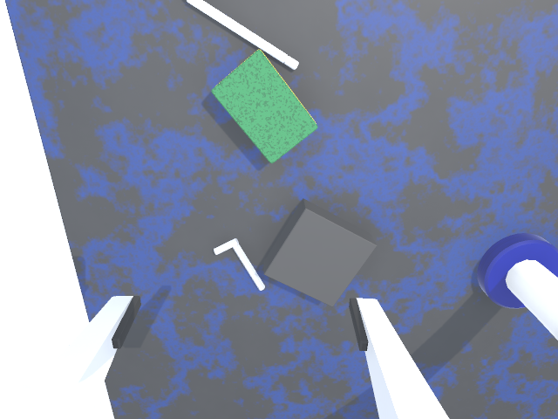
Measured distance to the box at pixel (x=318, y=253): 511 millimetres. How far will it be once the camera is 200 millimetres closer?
311 millimetres
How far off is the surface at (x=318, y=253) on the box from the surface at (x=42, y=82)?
roughly 369 millimetres
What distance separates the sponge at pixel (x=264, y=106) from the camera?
roughly 442 millimetres
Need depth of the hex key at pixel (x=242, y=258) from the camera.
roughly 540 millimetres
